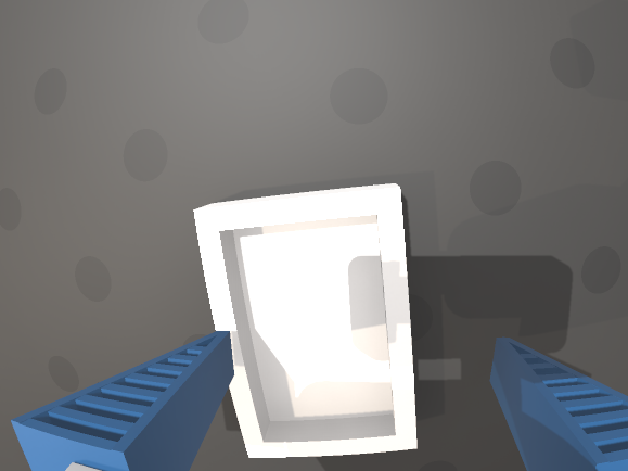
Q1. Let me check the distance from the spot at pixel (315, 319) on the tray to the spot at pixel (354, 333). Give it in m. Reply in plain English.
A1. Close to 0.014 m.

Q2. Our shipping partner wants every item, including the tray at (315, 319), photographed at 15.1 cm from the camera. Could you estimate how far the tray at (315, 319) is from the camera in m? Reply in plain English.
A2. The depth is 0.143 m.

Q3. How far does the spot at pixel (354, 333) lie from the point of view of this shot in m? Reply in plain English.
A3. Somewhere near 0.142 m.

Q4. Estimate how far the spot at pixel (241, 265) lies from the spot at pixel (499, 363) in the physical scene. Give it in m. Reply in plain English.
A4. 0.088 m or so.

